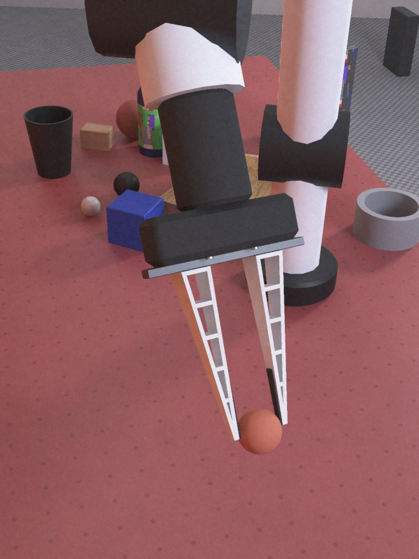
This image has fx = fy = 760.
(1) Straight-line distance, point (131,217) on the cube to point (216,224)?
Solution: The straight-line distance between point (131,217) on the cube and point (216,224) is 0.529 m.
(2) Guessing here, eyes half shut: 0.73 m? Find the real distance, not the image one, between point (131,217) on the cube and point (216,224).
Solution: In the real scene, point (131,217) on the cube and point (216,224) are separated by 0.529 m, point to point.
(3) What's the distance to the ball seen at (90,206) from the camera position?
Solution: The distance between the lens and the ball seen at (90,206) is 1.097 m.
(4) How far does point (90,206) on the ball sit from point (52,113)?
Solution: Going straight from point (90,206) on the ball to point (52,113) covers 0.21 m.
